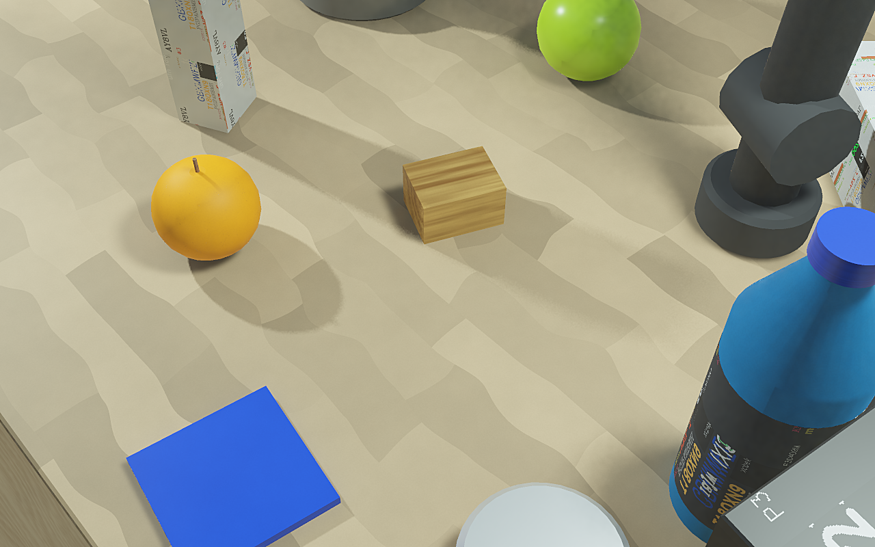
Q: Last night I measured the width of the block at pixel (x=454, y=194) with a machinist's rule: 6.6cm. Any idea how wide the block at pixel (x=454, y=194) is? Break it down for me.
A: Actual span: about 6.6 cm, as given
There's nothing to calculate: the width is 6.6 cm.
